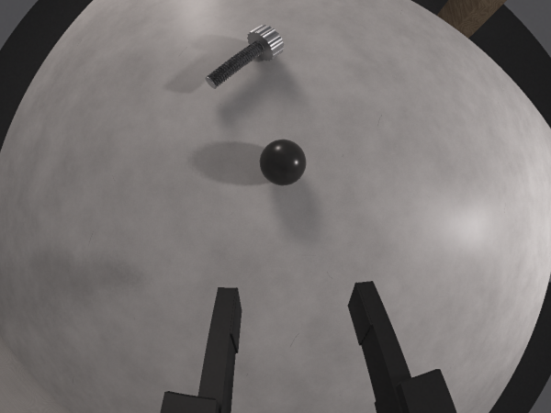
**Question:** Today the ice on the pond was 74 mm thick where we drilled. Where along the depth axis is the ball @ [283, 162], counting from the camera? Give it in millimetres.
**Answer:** Roughly 168 mm.

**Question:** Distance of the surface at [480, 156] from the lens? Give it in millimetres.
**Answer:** About 218 mm from the camera.

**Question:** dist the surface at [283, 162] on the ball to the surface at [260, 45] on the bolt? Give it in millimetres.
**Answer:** Straight line: 131 mm.

